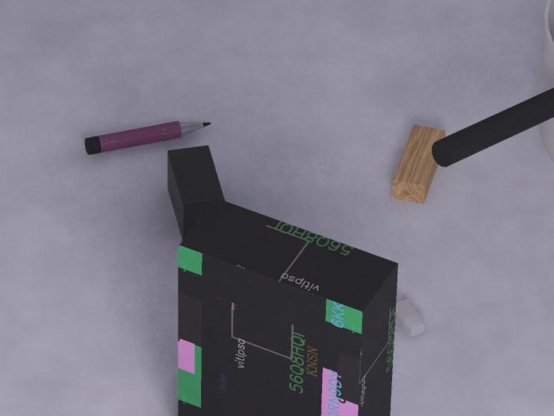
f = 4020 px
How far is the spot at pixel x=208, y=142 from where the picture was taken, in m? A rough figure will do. Approx. 3.3 metres.
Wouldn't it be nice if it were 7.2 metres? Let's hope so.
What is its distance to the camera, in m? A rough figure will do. Approx. 3.3 metres.
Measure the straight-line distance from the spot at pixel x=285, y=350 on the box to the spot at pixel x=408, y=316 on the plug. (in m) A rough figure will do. Approx. 0.2 metres.
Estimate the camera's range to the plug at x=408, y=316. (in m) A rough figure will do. Approx. 3.2 metres.
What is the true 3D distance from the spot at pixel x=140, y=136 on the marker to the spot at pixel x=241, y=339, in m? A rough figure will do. Approx. 0.4 metres.
